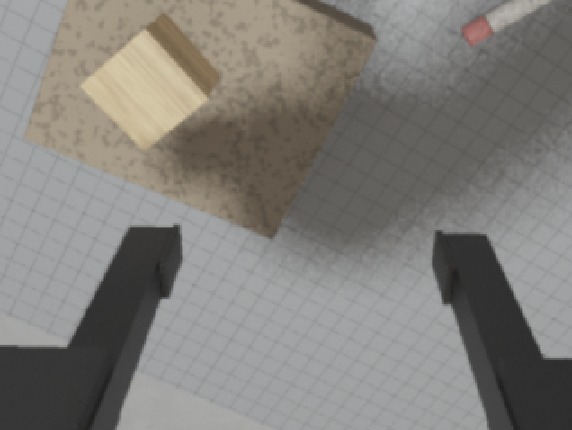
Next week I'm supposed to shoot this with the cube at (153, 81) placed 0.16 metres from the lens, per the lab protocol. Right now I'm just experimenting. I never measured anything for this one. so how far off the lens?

0.221 metres.

